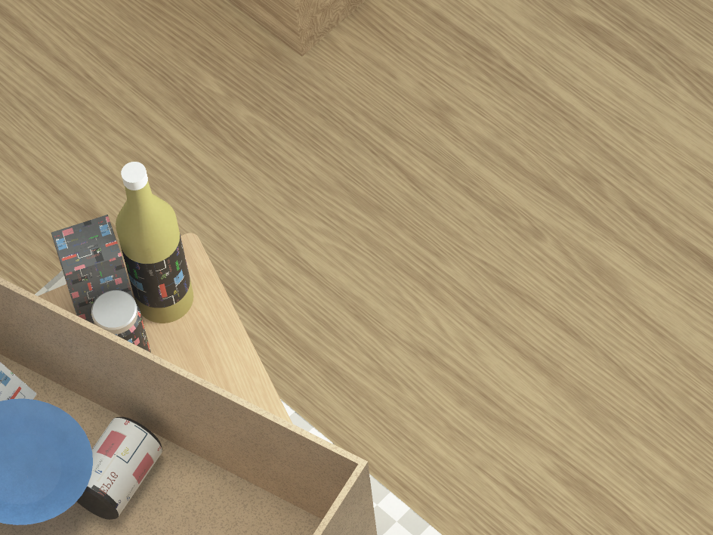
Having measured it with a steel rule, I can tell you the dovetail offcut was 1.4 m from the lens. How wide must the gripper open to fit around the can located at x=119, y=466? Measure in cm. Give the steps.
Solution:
Distance from the camera ≈ 317.8 cm
Edges: (92, 452), (140, 484)
Span in pixels = √((140 - 92)² + (484 - 452)²) = 58 px
Focal length ≈ 2590 px
Physical span = distance from the camera × span in pixels / focal length = 317.8 × 58 / 2590 = 7.1 cm
